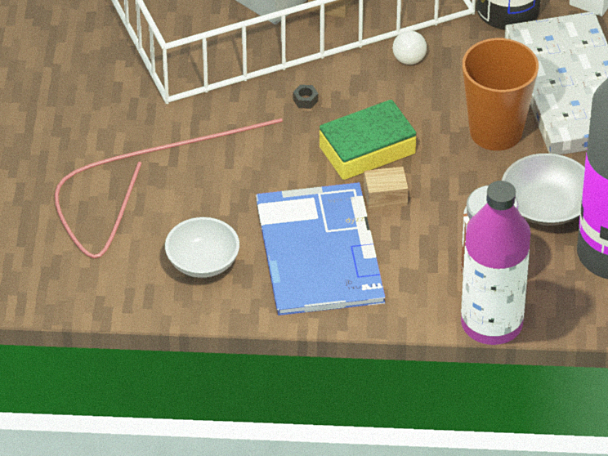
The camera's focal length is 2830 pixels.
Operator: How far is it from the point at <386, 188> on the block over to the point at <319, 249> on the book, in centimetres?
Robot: A string stretched from the point at <386, 188> on the block to the point at <319, 249> on the book would measure 11 cm.
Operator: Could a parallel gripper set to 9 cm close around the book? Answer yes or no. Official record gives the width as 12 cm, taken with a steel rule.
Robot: No
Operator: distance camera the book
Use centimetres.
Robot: Measured from the camera, the book is 318 cm away.
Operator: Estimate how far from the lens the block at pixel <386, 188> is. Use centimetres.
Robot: The block at pixel <386, 188> has a depth from the camera of 322 cm.
